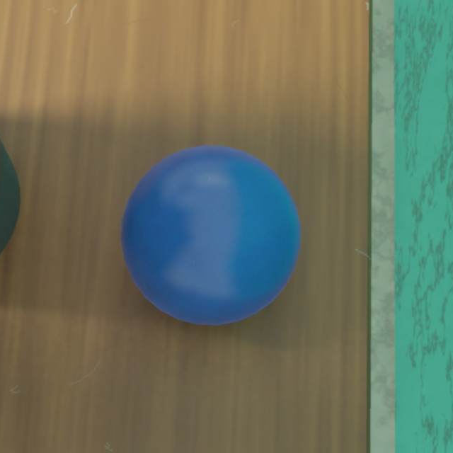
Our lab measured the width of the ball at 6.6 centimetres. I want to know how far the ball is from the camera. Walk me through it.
Physical size = 6.6 cm (as stated)
Edge pixels: (131, 195), (290, 275)
Size in the image = sqrt((290 - 131)^2 + (275 - 195)^2) = 178 px
Focal length: about 1010 px
Distance = focal length * physical size / size in the image = 1010 * 6.6 / 178 = 37.4 cm
